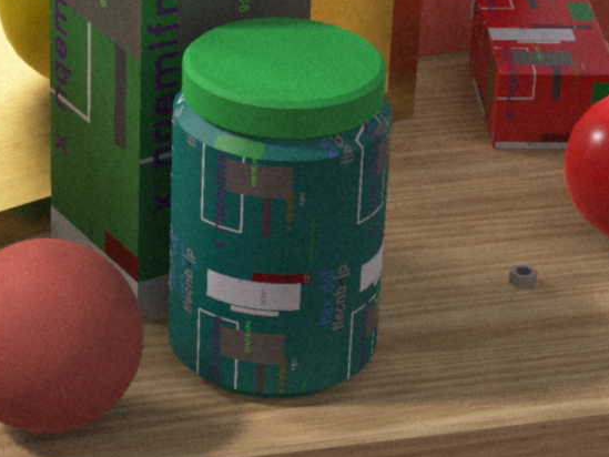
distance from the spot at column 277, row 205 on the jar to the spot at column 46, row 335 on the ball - 9 centimeters
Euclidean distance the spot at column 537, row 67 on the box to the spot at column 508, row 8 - 6 centimeters
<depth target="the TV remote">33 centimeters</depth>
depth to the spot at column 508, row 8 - 111 centimeters
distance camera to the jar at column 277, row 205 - 85 centimeters
